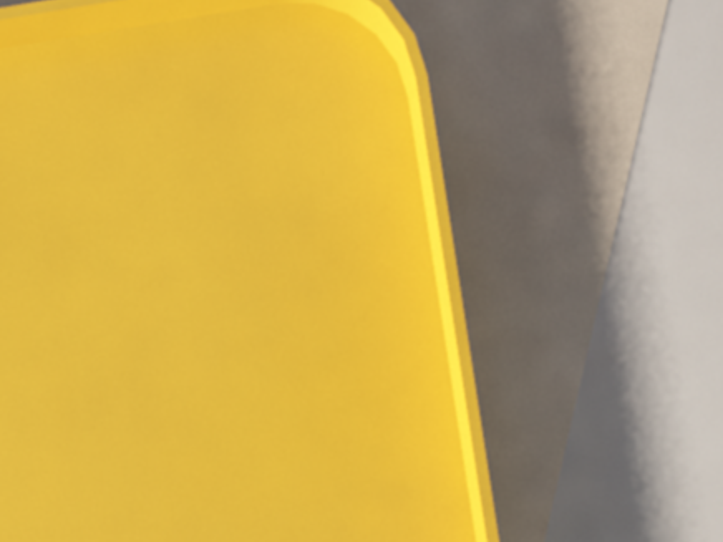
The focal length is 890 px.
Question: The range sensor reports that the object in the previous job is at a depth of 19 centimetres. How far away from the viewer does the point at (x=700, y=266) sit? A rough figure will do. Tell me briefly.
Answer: Estimated at 24 centimetres.

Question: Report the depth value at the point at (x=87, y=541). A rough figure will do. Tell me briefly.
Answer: Roughly 22 centimetres.

